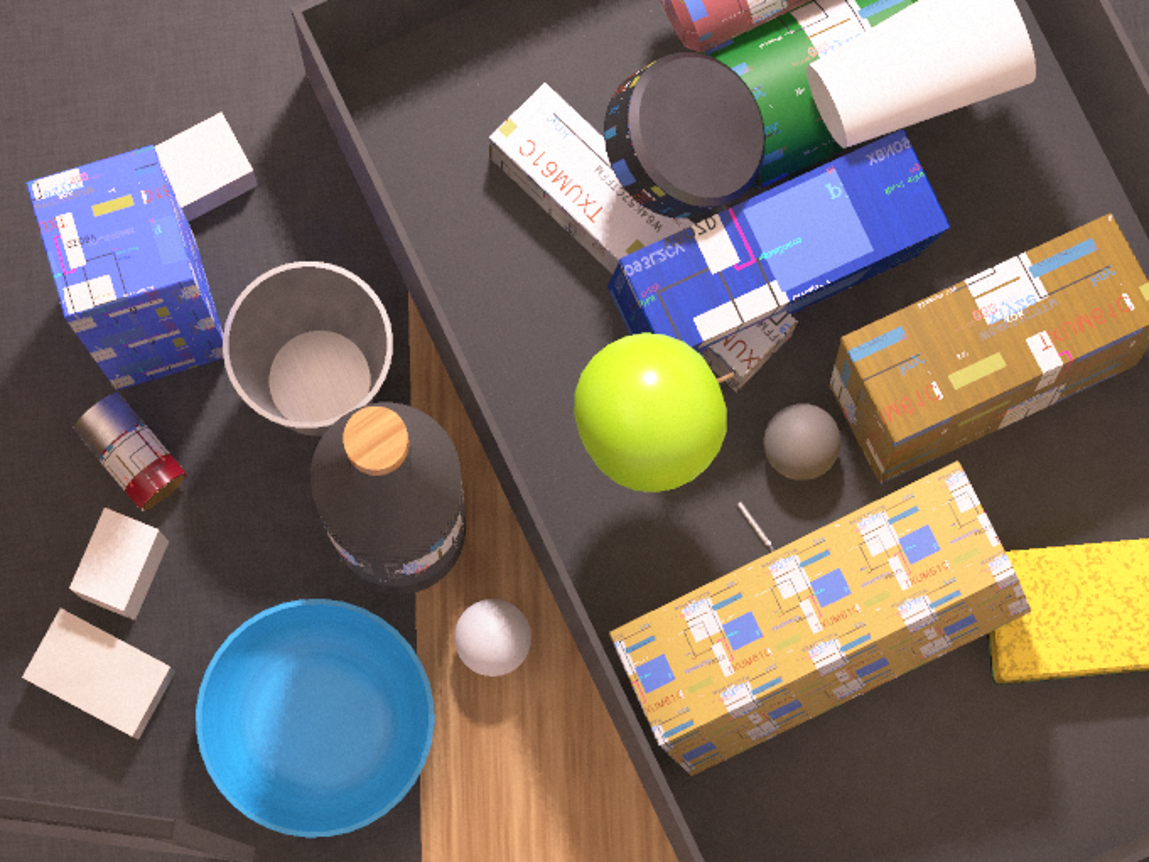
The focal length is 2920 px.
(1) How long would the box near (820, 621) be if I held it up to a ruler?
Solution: Approx. 0.21 m
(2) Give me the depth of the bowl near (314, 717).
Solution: Approx. 1.63 m
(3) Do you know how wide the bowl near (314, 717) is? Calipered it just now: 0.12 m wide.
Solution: 0.12 m
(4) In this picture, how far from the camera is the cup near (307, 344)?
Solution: Approx. 1.53 m
